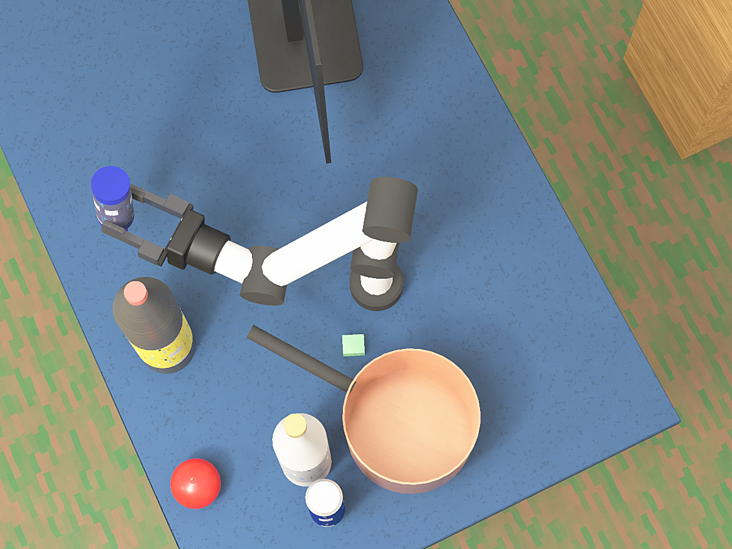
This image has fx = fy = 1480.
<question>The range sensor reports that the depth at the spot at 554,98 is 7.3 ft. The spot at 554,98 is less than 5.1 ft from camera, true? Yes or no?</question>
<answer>No.</answer>
